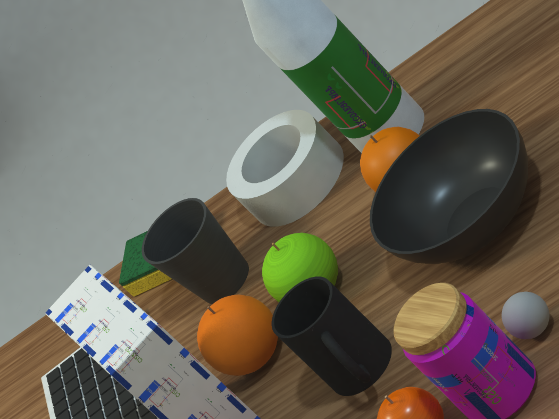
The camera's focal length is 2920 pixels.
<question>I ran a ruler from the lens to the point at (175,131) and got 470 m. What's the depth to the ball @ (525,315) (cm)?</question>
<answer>260cm</answer>
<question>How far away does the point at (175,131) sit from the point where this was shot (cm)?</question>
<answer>Roughly 466cm. The 470 m figure must have the wrong number or unit.</answer>
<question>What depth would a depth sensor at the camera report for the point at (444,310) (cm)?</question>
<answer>253cm</answer>
